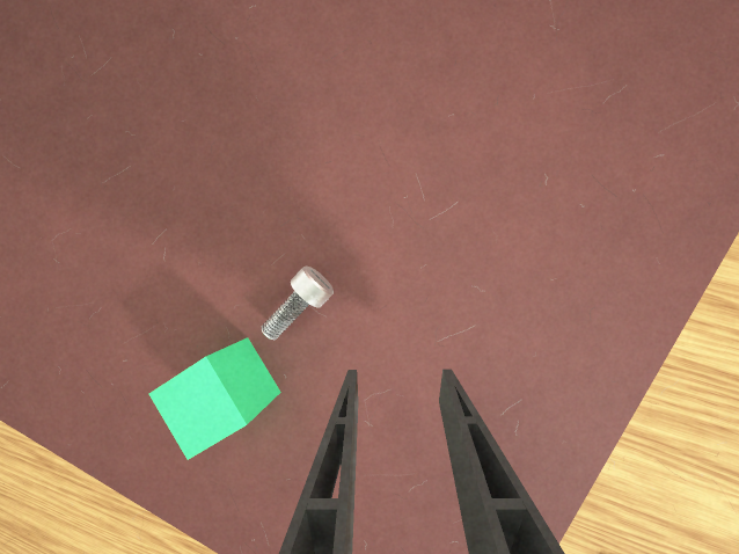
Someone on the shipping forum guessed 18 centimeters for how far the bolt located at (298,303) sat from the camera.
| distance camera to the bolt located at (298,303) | 15 centimeters. |
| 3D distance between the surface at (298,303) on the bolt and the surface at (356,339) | 3.4 centimeters. |
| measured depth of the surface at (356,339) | 16 centimeters. |
